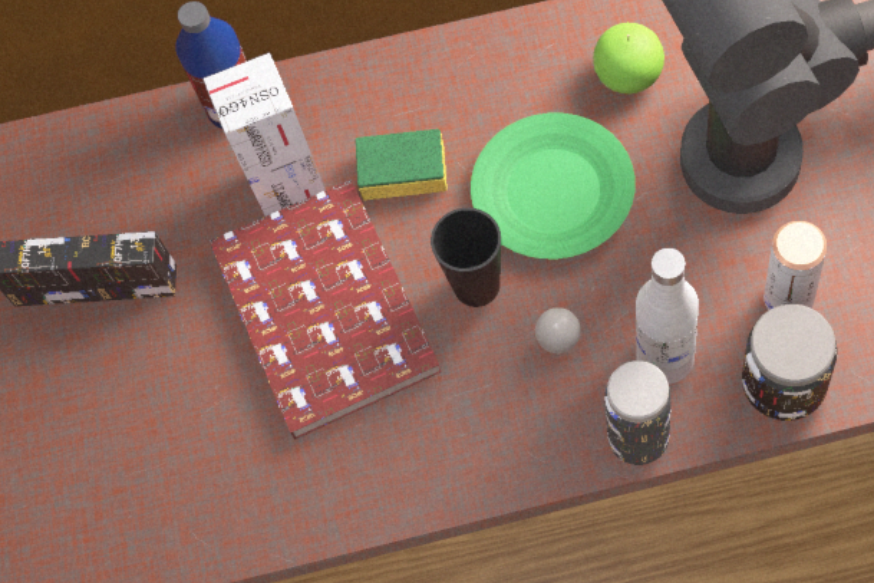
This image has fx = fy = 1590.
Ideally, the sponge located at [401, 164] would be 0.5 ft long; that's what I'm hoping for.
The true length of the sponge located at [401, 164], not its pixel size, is 0.3 ft.
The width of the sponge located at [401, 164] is 0.2 ft.
